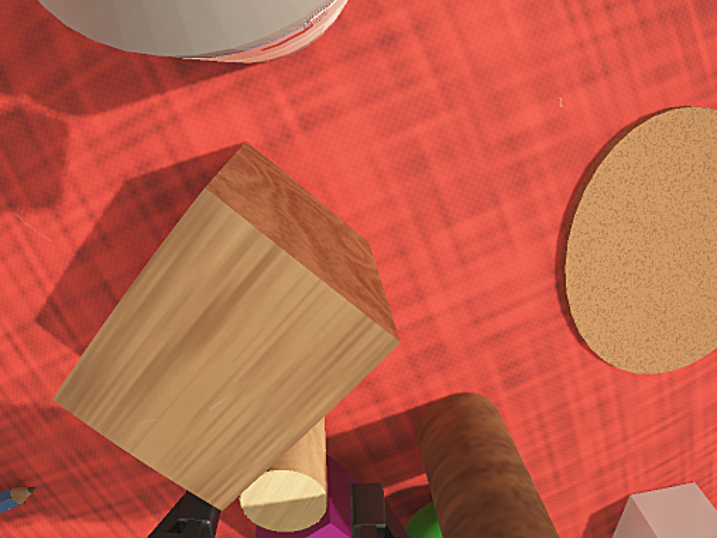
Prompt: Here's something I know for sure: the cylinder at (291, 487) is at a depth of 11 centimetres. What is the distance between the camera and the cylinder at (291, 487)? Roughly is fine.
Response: 11 centimetres

